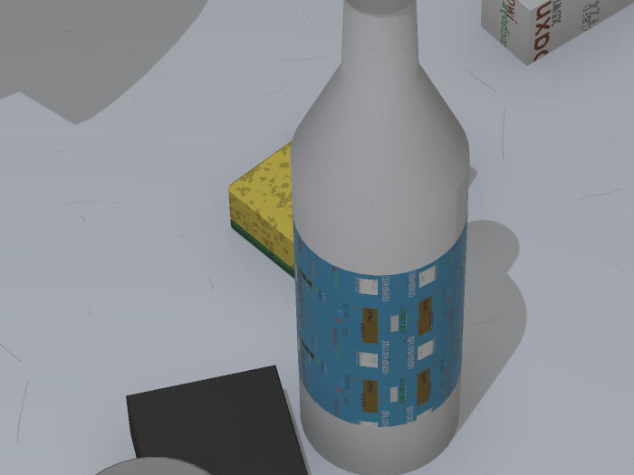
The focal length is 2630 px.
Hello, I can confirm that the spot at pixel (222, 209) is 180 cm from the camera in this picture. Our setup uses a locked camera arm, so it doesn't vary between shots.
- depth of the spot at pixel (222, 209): 180 cm.
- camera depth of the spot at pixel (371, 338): 154.7 cm.
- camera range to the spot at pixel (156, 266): 176.9 cm.
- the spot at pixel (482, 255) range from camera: 177 cm.
